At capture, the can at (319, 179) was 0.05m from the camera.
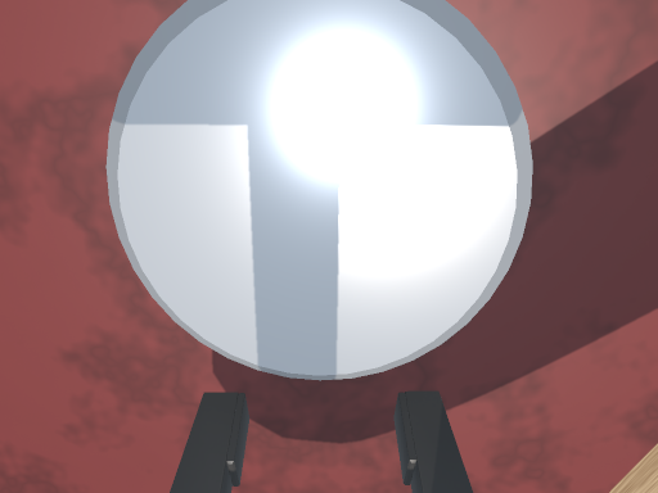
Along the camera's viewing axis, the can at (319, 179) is 0.05m out.
